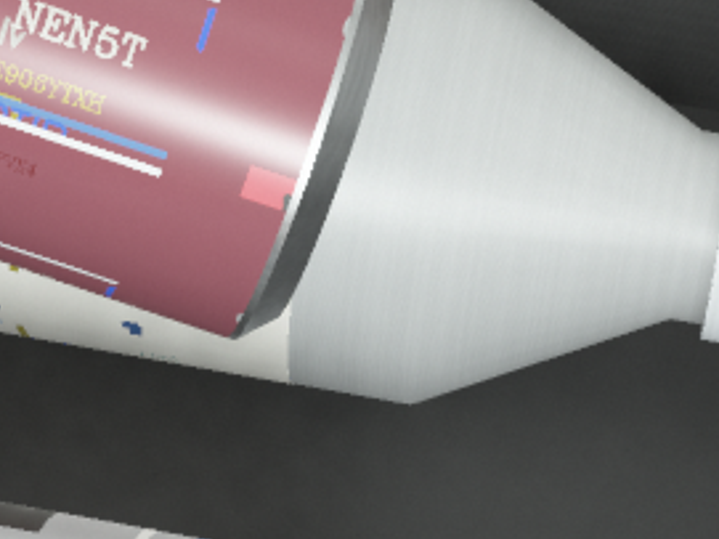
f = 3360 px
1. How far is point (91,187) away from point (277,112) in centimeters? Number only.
2.3
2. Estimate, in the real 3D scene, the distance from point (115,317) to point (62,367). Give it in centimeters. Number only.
3
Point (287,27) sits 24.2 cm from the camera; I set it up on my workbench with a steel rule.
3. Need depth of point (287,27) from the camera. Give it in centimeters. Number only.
24.2
